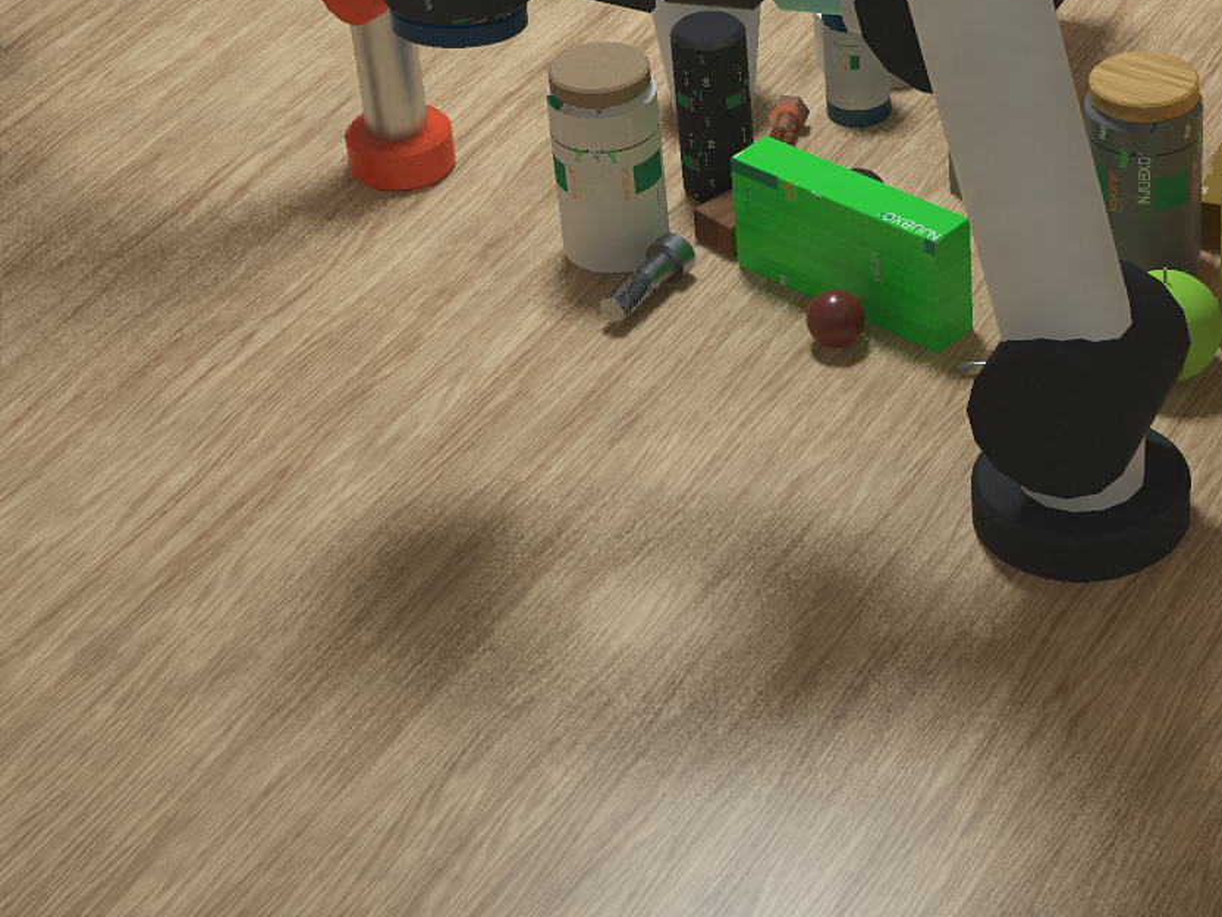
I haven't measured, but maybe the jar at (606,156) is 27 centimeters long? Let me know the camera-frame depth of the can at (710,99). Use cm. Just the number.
223

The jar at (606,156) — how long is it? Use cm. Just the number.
16

